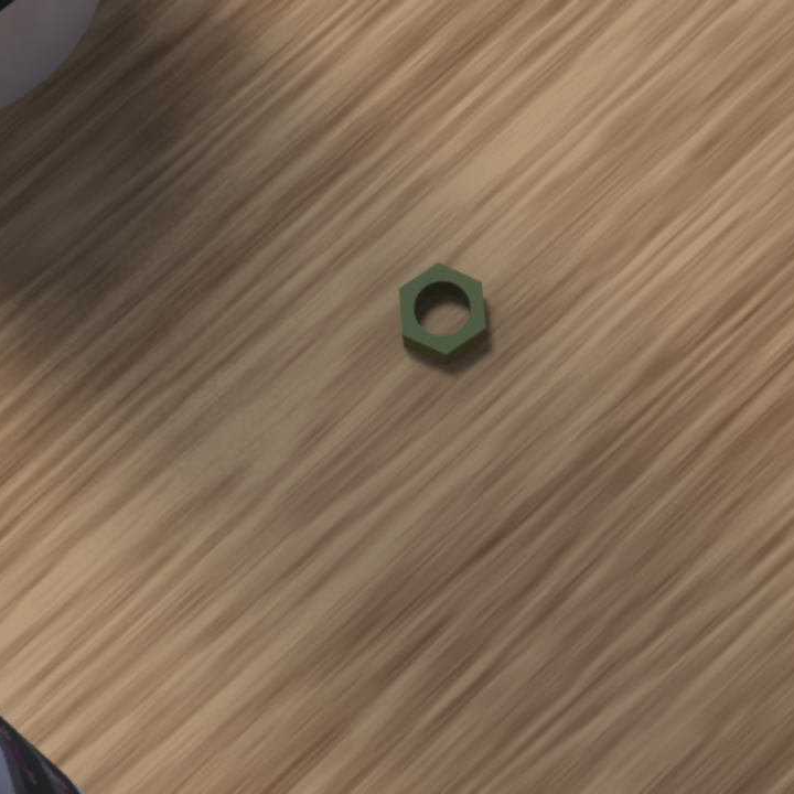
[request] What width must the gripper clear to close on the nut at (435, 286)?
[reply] 0.6 in
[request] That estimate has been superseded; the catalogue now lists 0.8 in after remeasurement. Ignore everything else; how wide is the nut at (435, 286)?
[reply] 0.8 in
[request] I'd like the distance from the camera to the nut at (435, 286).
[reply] 28.3 in
